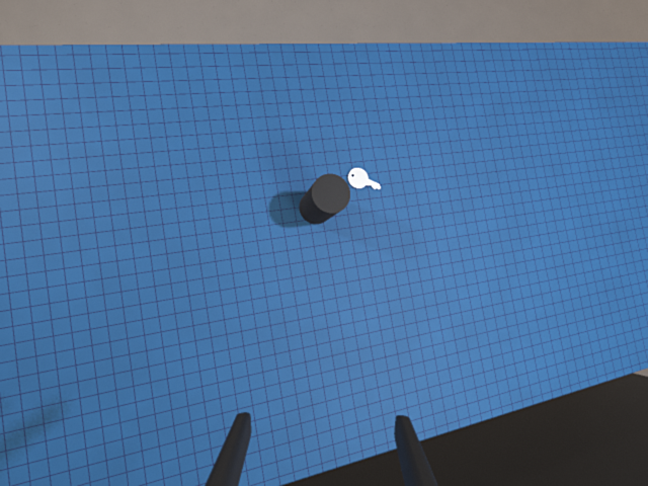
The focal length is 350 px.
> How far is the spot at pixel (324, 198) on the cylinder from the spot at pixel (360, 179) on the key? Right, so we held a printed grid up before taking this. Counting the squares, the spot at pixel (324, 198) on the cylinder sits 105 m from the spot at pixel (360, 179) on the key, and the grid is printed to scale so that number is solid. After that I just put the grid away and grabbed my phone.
About 105 millimetres, going by the photo. Is 105 m a typo?
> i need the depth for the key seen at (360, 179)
441 millimetres
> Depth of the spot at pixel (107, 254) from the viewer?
368 millimetres
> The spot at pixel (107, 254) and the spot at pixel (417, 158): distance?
383 millimetres
